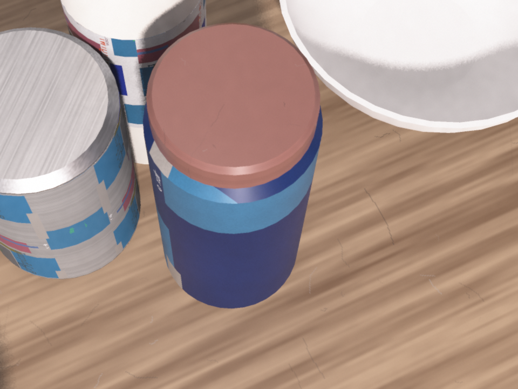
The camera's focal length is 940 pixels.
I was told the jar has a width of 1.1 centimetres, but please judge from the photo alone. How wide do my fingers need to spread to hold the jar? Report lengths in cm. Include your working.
Depth ~ 33.8 cm
Edge pixels: (149, 165), (315, 165)
Apparent size = 315 - 149 = 166 px
Physical size = depth * apparent size / focal length = 33.8 * 166 / 940 = 6.0 cm
